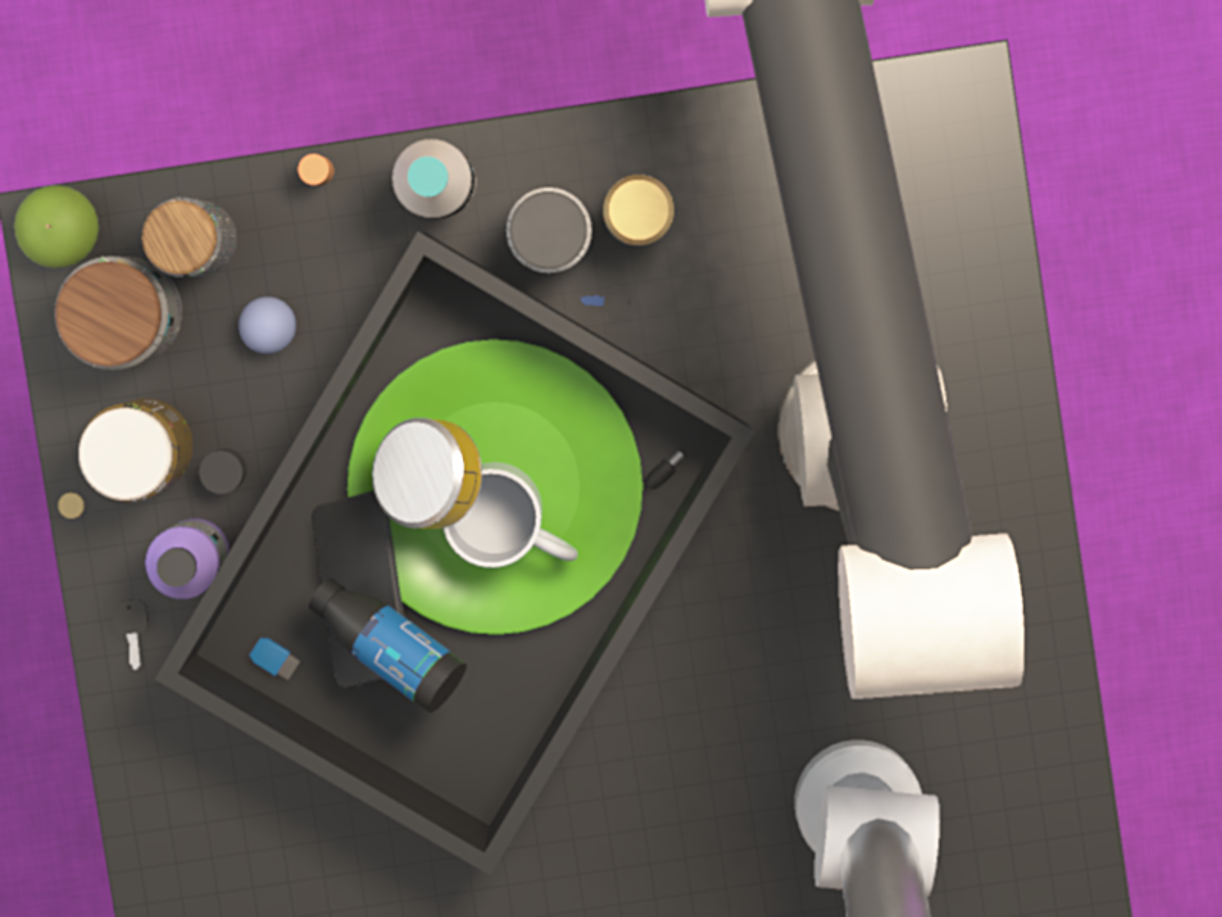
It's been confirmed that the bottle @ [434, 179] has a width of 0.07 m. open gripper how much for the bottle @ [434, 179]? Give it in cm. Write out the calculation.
Real size ≈ 7.0 cm (from the question)
Answer: 7.0 cm
